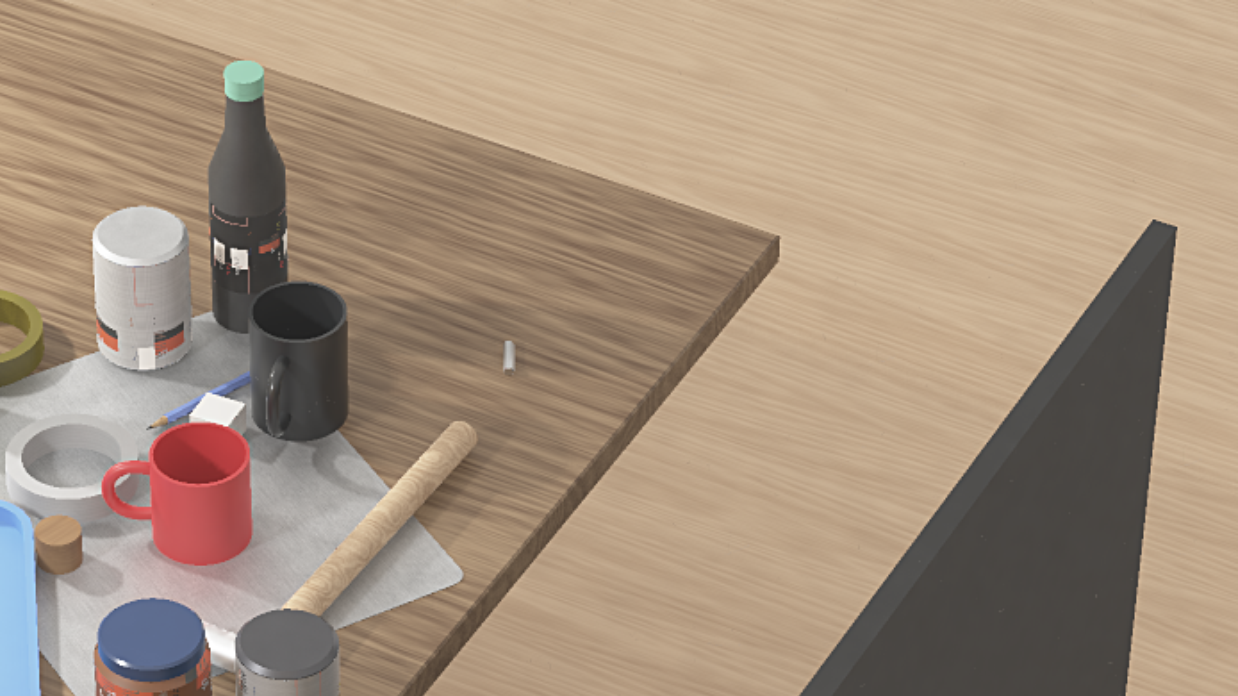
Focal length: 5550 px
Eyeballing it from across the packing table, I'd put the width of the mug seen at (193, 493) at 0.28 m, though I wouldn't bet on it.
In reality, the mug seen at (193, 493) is 0.11 m wide.
